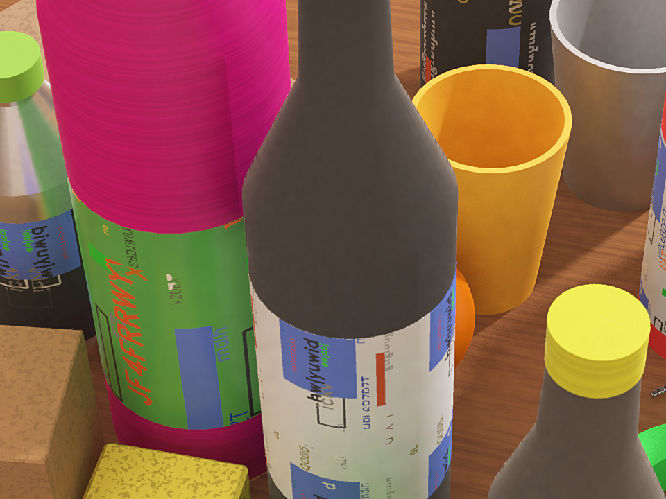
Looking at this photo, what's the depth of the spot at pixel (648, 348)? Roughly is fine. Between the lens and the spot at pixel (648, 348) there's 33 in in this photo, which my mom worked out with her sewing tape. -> 33 in from the camera.
